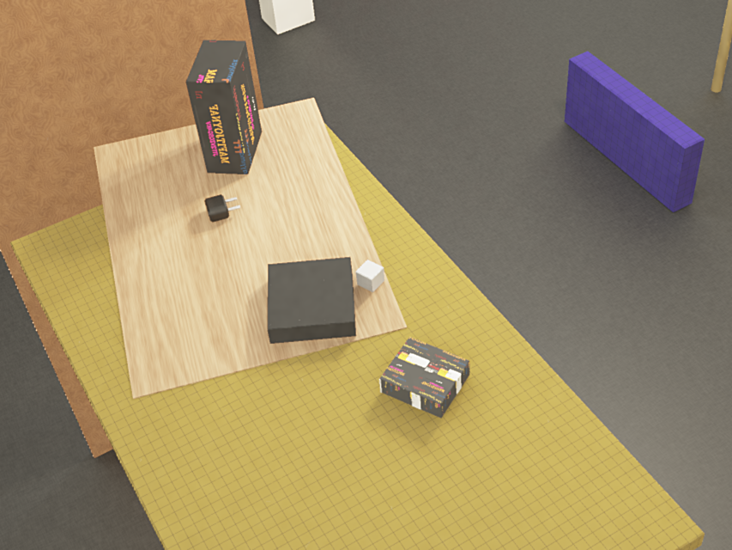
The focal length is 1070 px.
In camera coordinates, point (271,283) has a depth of 140.1 centimeters.
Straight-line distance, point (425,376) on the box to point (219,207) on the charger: 42.6 centimeters.
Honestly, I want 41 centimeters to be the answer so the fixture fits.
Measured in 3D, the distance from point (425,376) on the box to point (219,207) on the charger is 42.6 centimeters.
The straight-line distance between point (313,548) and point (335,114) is 207.4 centimeters.
